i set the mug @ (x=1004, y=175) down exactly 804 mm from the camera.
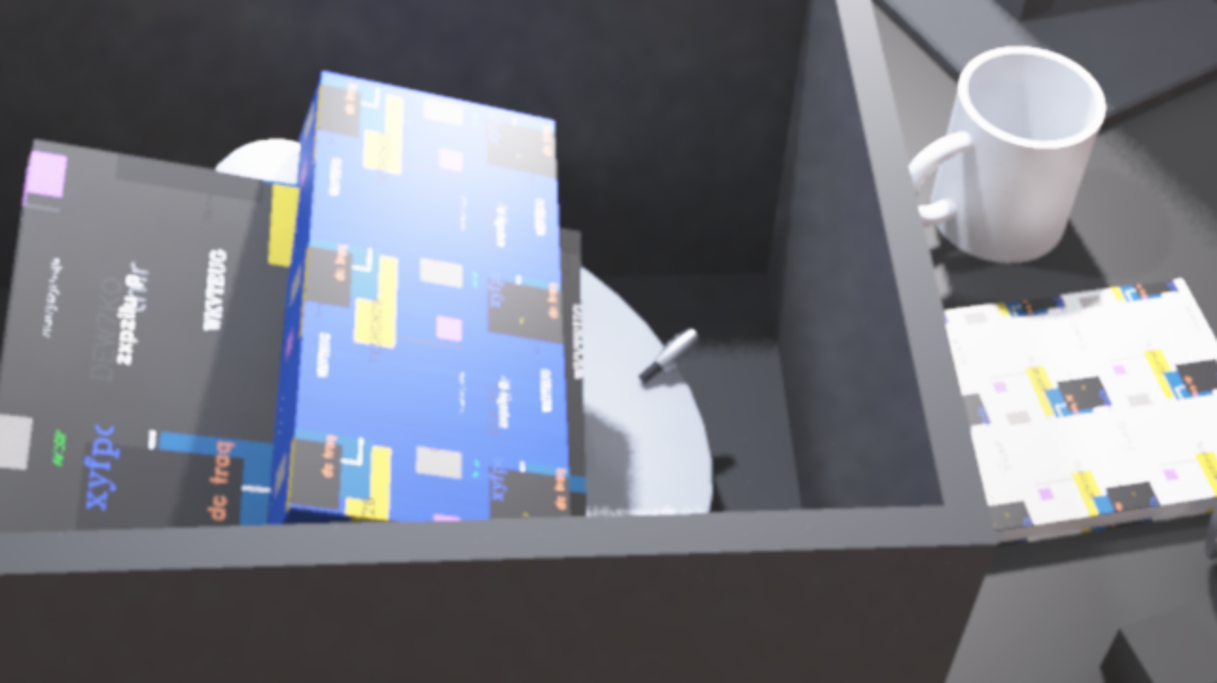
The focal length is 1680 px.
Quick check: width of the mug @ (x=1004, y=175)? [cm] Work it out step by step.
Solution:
Depth = 80.4 cm (given)
Endpoints: (948, 132), (1079, 177)
Size in pixels = sqrt((1079 - 948)^2 + (177 - 132)^2) = 139 px
Real size = depth * size in pixels / focal length = 80.4 * 139 / 1680 = 6.7 cm
